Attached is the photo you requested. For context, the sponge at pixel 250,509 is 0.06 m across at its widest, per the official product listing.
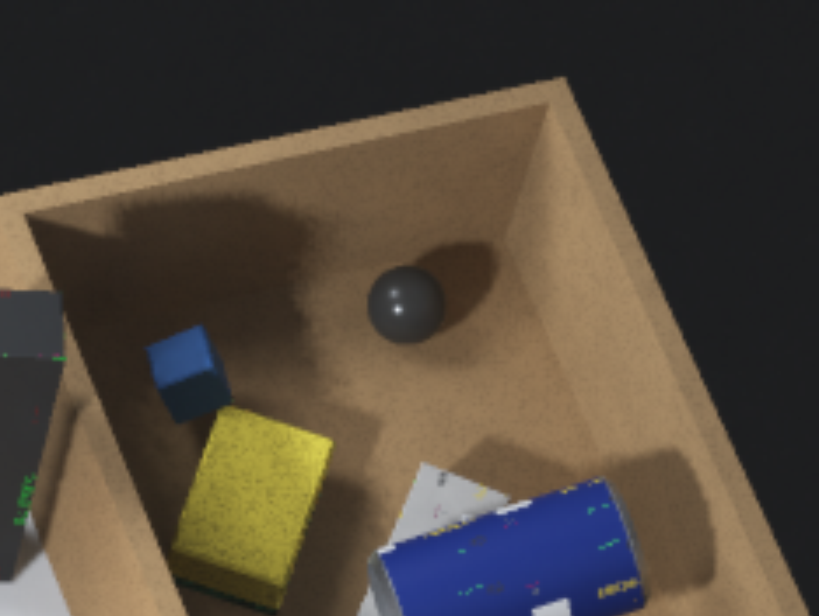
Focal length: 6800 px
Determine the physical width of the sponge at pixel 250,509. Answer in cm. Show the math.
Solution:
Real span ≈ 6.0 cm, as given
Answer: 6.0 cm
